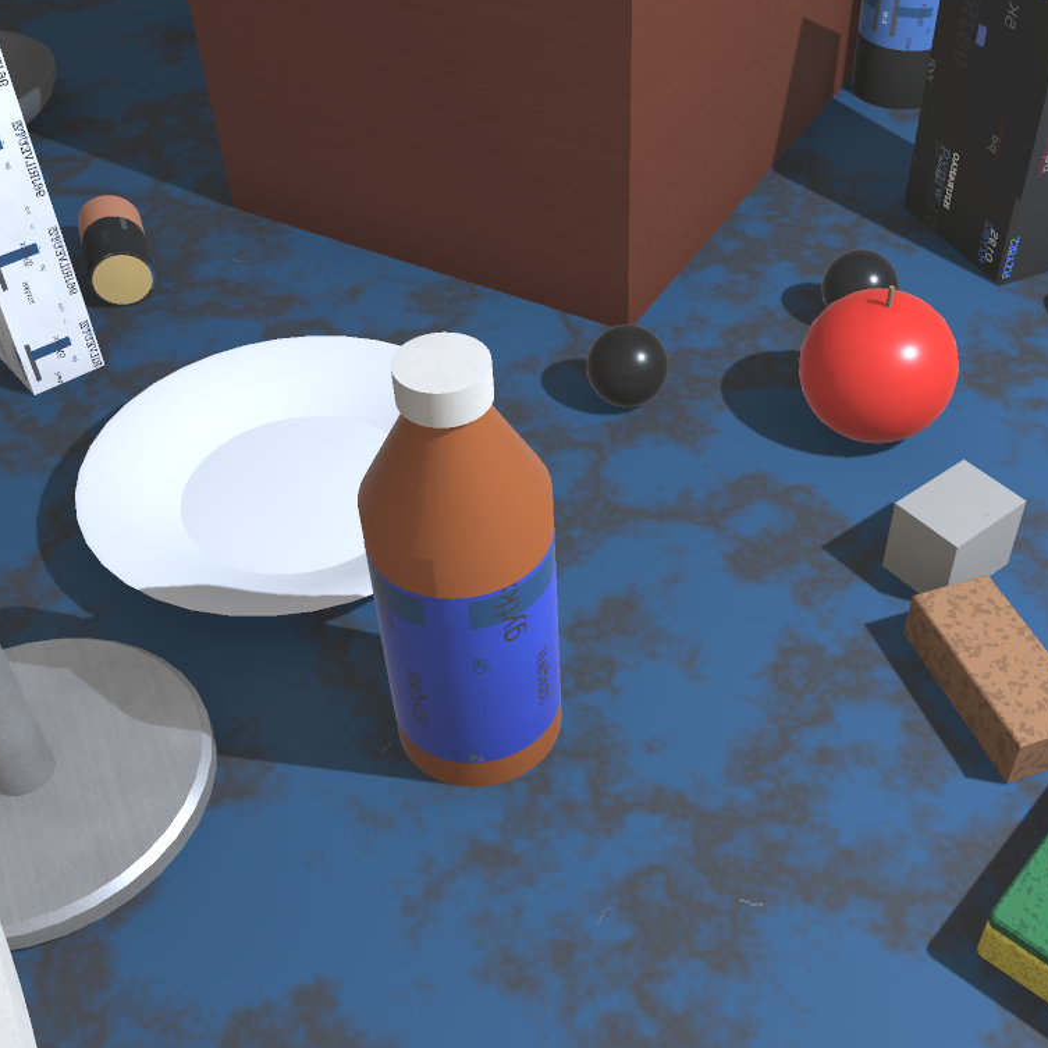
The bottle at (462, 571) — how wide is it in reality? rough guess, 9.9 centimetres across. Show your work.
Distance ≈ 43.1 cm
Edge pixels: (368, 564), (554, 554)
Apparent size = √((554 − 368)² + (564 − 554)²) = 186 px
Focal length ≈ 1330 px
True size = distance × apparent size / focal length = 43.1 × 186 / 1330 = 6.0 cm
